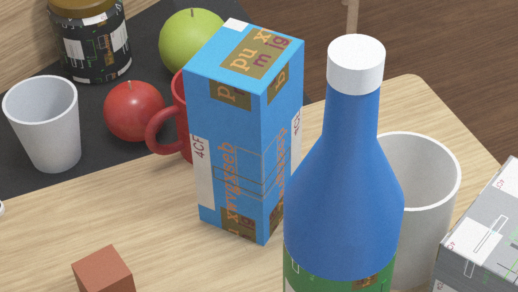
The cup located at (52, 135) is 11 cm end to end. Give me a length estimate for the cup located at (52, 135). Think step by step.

Real span = 11.0 cm (as stated)
Answer: 11.0 cm
